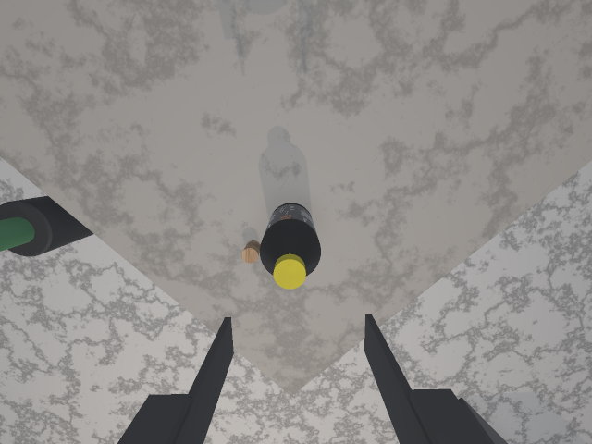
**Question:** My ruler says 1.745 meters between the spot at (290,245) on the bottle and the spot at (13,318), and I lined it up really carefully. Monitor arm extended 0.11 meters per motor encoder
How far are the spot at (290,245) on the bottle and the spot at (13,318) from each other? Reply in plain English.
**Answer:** It comes to 1.745 meters.

